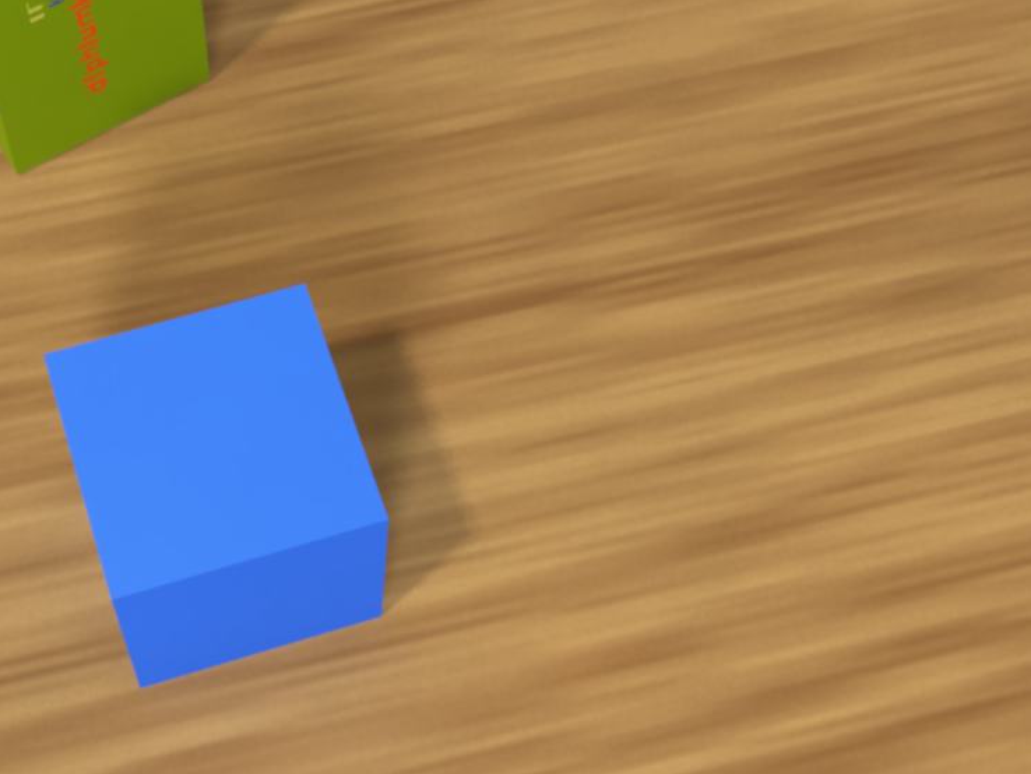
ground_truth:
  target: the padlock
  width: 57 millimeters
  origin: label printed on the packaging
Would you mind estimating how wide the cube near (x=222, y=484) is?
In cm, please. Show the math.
Depth ≈ 21.9 cm
Endpoints: (90, 521), (360, 444)
Span in pixels = √((360 - 90)² + (521 - 444)²) = 281 px
Focal length ≈ 1770 px
Actual span = depth × span in pixels / focal length = 21.9 × 281 / 1770 = 3.5 cm
